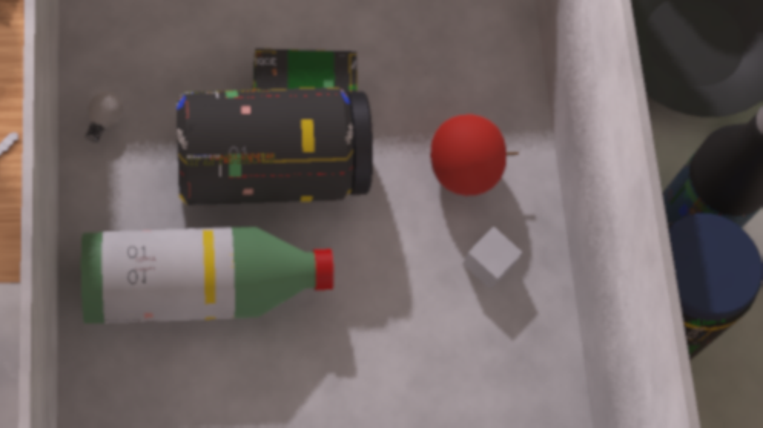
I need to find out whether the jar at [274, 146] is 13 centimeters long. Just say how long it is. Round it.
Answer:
14 centimeters
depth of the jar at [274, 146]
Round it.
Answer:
114 centimeters
